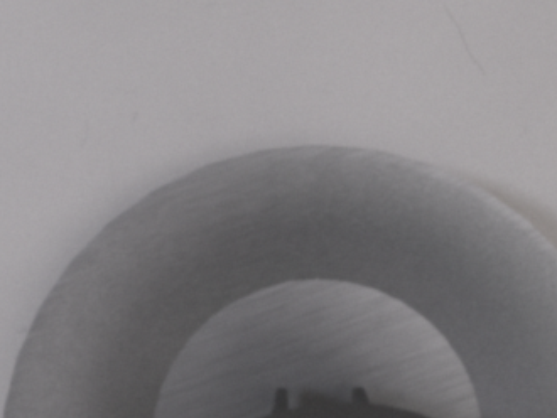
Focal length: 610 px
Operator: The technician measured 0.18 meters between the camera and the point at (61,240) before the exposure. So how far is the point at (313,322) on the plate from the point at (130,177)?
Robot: 0.068 meters
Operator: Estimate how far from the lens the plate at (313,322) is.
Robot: 0.174 meters
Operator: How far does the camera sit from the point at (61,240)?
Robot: 0.18 meters
